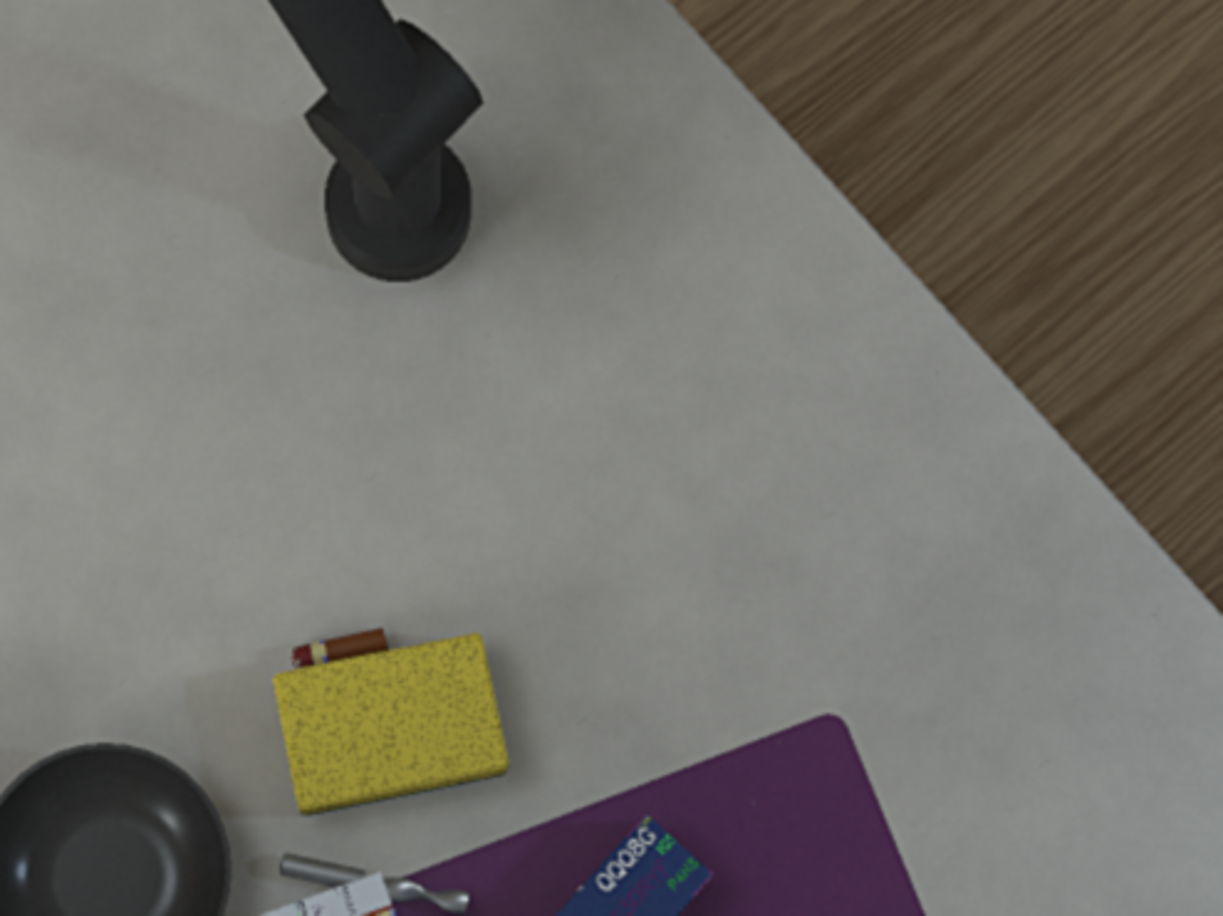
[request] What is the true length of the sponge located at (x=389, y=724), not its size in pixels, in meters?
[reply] about 0.11 meters
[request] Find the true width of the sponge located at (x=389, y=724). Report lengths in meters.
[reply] about 0.07 meters
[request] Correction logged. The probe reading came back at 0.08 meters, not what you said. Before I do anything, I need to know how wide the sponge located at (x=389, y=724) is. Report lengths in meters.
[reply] 0.08 meters
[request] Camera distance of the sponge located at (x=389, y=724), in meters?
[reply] about 2.02 meters
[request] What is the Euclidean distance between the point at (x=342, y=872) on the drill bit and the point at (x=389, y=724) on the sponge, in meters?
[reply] about 0.09 meters
